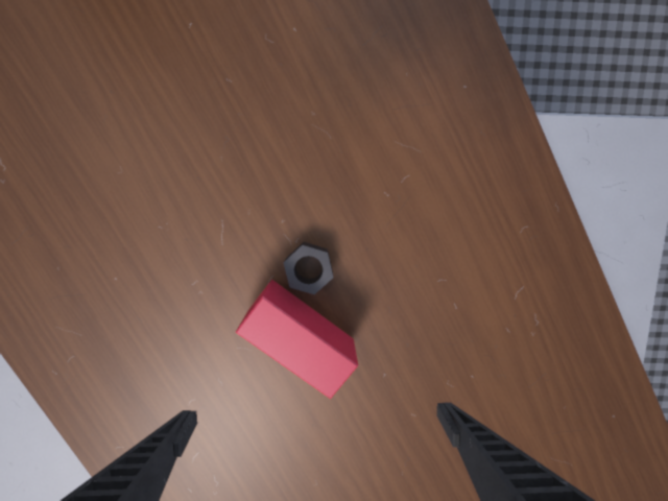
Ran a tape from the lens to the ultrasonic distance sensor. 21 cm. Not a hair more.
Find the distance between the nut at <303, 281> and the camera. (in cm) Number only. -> 29.2
